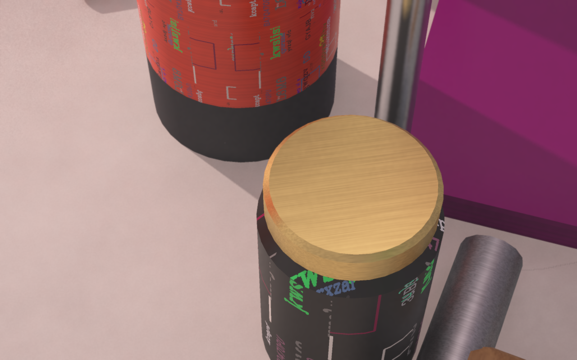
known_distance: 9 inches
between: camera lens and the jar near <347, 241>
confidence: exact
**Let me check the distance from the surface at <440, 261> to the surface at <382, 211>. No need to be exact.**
3 inches

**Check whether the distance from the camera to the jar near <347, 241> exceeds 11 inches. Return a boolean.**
false

